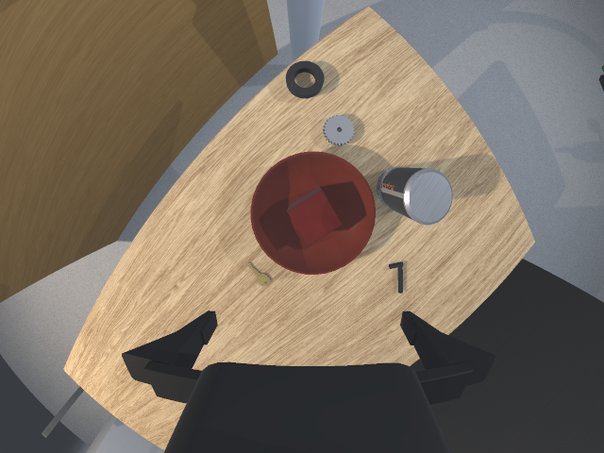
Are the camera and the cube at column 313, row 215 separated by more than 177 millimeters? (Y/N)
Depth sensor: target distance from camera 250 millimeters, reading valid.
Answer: Y
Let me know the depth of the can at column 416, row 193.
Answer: about 199 millimeters
